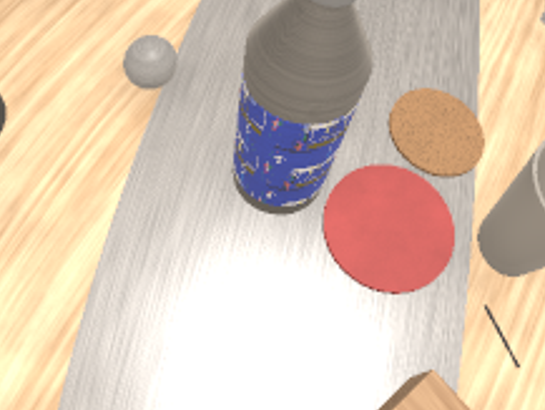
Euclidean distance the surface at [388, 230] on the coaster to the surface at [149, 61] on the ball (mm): 216
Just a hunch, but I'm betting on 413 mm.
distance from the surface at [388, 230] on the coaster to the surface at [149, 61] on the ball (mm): 216
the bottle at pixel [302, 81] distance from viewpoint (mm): 258
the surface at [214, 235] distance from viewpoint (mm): 381
